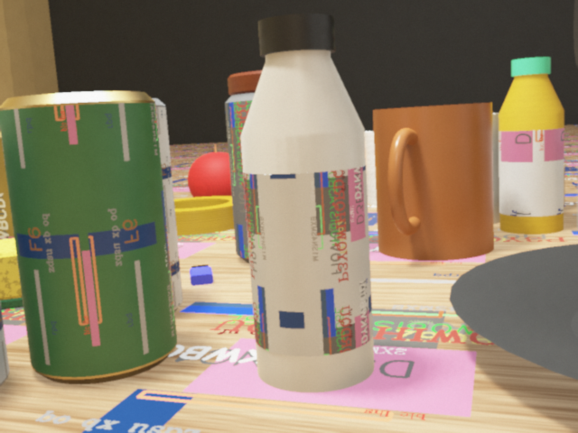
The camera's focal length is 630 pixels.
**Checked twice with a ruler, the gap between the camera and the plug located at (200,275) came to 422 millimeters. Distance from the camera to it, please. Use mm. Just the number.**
422

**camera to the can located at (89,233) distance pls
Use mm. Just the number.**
256

